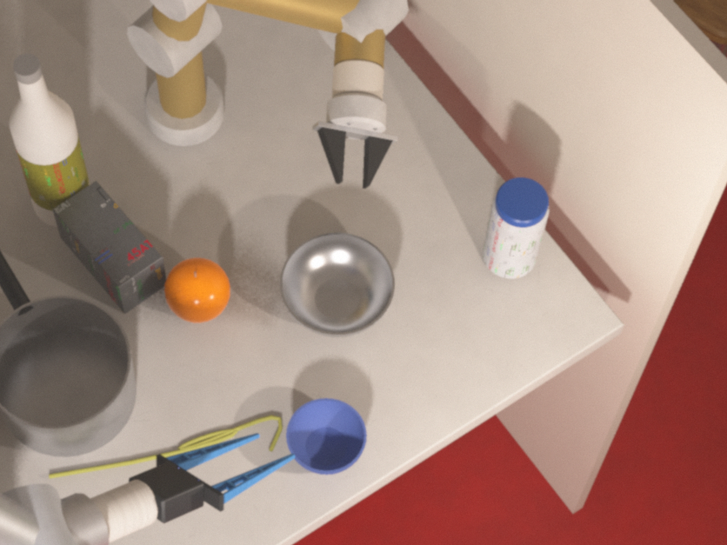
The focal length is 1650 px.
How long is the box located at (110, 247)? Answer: 0.16 metres
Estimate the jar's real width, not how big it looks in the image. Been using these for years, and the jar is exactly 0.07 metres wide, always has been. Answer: 0.07 metres
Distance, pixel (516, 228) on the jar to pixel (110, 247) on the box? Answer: 0.53 metres
